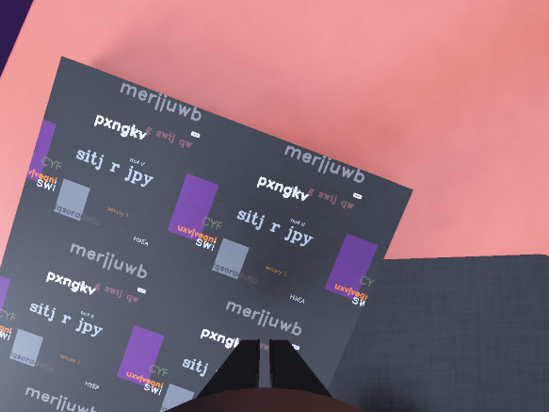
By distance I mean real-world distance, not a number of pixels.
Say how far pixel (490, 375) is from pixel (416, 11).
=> About 17.4 cm
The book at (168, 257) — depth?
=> About 17.7 cm
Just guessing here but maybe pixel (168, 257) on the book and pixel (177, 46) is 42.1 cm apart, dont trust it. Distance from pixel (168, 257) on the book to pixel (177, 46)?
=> About 9.3 cm
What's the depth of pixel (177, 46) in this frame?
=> About 18.7 cm
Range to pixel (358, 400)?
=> About 21.3 cm
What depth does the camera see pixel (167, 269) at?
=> About 17.8 cm
